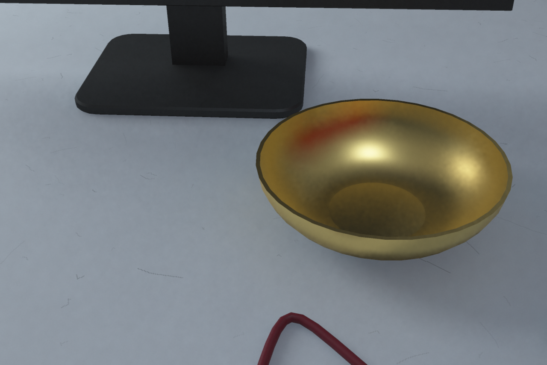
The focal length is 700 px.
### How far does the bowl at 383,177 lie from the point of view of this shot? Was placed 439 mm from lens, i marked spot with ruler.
439 mm

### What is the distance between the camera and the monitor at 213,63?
562 mm

